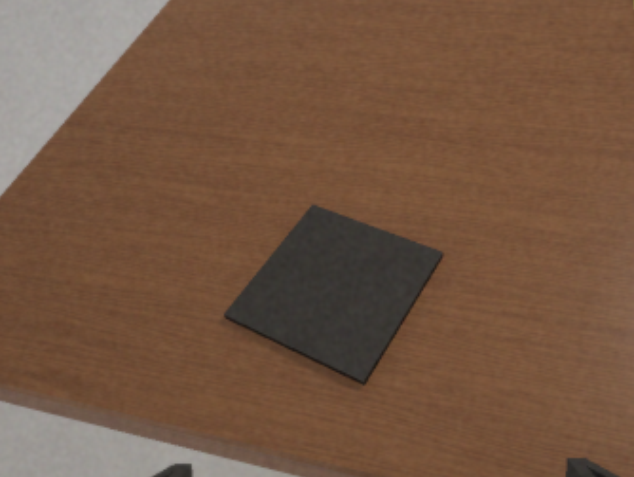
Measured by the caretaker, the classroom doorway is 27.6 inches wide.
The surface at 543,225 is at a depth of 12.4 inches.
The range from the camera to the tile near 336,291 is 12.1 inches.
